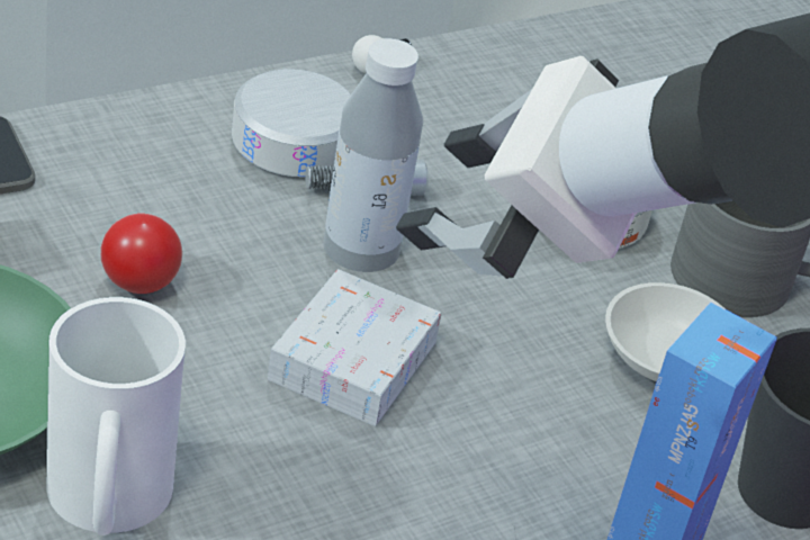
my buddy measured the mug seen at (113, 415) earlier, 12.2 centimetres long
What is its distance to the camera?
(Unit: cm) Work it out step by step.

True size = 12.2 cm, as given
Endpoints: (112, 532), (118, 299)
Size in the image = sqrt((118 - 112)^2 + (532 - 299)^2) = 233 px
Focal length ≈ 1840 px
Distance from the camera = focal length * true size / size in the image = 1840 * 12.2 / 233 = 96.3 cm
